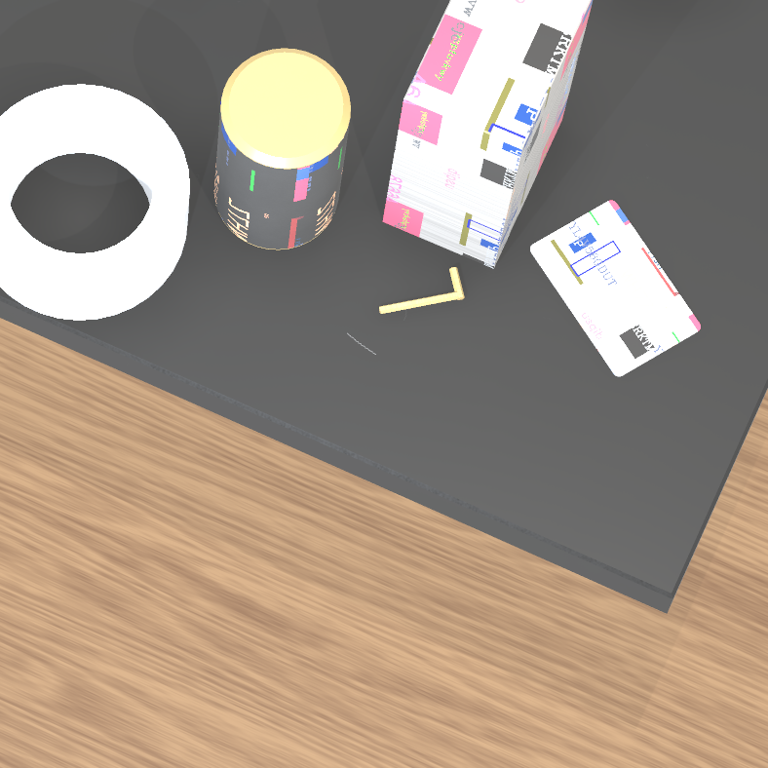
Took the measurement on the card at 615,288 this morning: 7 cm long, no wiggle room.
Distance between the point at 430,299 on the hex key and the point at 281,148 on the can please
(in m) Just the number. 0.12
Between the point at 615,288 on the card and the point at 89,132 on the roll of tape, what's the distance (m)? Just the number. 0.24
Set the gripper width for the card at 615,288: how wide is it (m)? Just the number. 0.04
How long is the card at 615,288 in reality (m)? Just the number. 0.07
